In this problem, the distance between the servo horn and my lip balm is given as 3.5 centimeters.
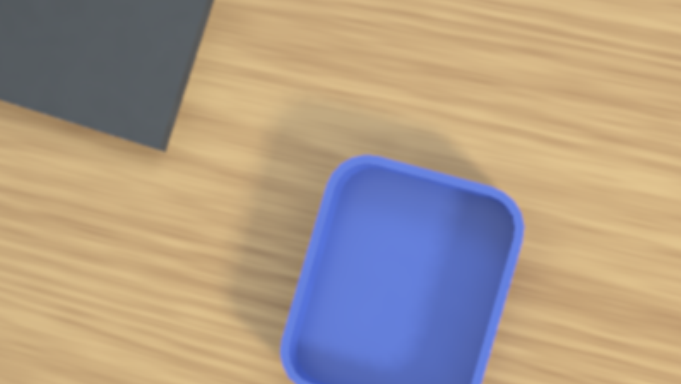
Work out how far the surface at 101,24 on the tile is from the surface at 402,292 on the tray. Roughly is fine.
18 centimeters.

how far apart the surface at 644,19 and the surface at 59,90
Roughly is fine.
25 centimeters.

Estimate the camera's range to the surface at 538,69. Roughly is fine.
47 centimeters.

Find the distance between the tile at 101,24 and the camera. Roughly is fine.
49 centimeters.

